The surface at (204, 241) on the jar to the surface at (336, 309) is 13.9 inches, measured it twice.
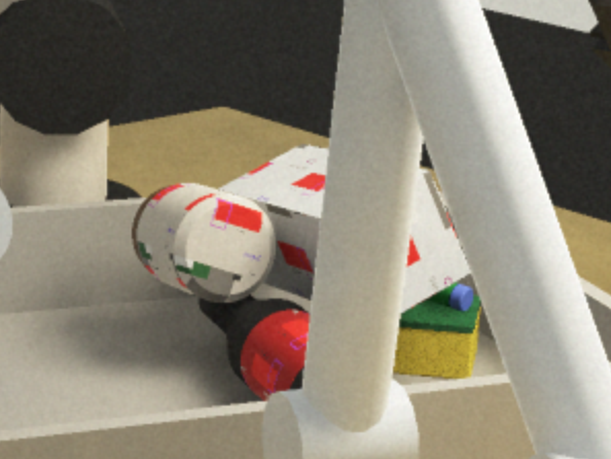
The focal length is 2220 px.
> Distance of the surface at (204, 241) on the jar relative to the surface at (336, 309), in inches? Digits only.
13.9
